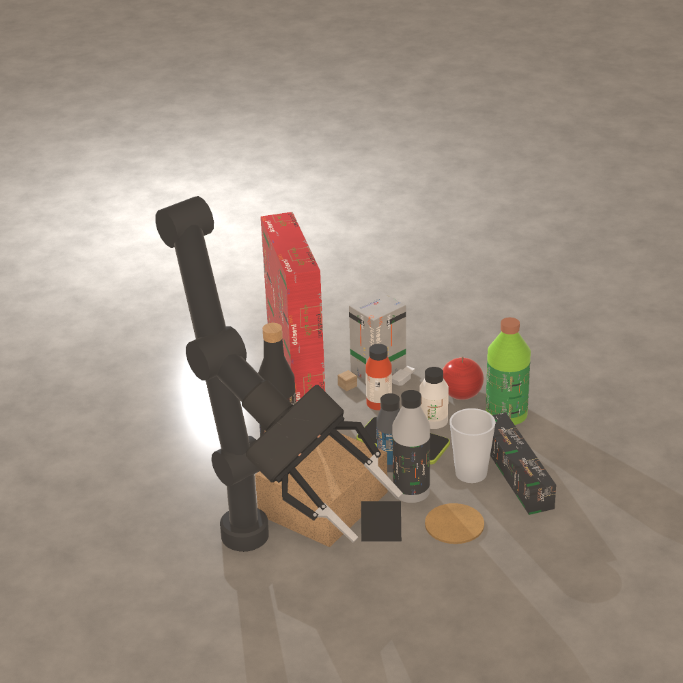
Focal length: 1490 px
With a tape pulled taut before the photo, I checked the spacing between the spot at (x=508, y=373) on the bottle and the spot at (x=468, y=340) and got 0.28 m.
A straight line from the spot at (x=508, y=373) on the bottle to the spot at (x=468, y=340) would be 0.28 m long.
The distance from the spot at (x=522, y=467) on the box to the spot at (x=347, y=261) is 0.76 m.
